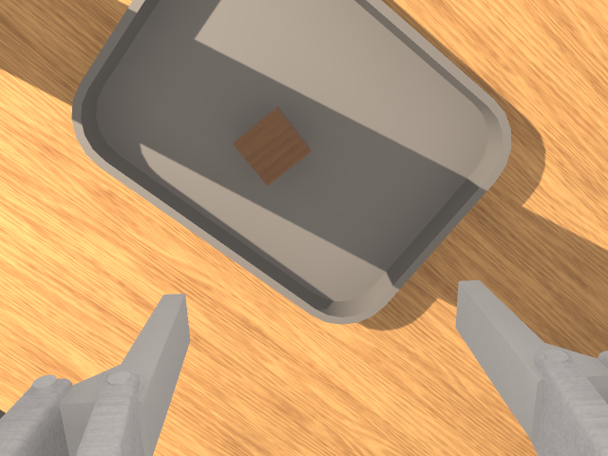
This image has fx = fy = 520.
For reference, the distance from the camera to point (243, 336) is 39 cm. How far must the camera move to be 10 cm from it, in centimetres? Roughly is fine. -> 29 cm.
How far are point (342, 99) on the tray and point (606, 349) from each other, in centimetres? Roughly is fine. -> Roughly 28 cm.
